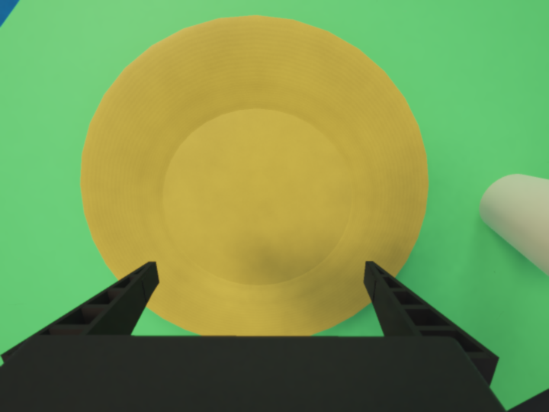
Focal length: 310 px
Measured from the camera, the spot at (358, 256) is 26 cm away.
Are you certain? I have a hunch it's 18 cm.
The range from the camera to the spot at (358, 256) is 26 cm.
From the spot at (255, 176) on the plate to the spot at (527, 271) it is 26 cm.
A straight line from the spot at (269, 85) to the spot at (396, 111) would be 9 cm long.
